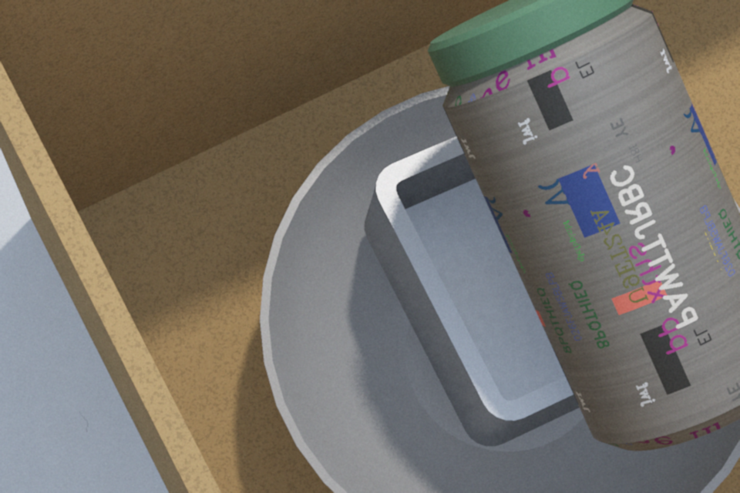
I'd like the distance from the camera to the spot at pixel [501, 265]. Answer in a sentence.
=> The spot at pixel [501, 265] is at a depth of 0.694m.
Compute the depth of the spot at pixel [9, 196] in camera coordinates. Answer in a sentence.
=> Seen from the camera, the spot at pixel [9, 196] lies at a depth of 0.736m.
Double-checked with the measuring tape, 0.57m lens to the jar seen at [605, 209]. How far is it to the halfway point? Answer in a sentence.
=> It works out to 0.285m.
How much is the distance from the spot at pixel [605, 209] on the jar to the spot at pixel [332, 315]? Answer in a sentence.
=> A string stretched from the spot at pixel [605, 209] on the jar to the spot at pixel [332, 315] would measure 0.162m.
